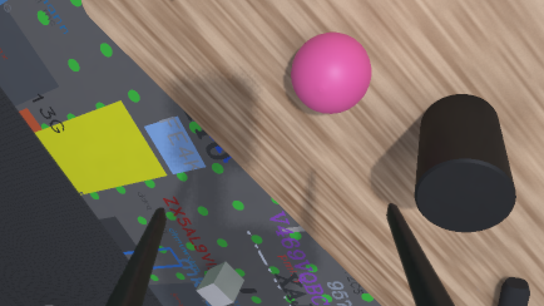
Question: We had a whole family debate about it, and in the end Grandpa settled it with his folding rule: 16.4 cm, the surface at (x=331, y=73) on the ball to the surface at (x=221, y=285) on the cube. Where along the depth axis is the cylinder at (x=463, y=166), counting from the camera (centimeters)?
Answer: 12.1 cm

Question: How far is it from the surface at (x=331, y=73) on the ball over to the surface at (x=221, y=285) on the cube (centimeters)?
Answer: 16.4 cm

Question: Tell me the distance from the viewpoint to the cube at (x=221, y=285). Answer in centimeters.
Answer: 25.1 cm

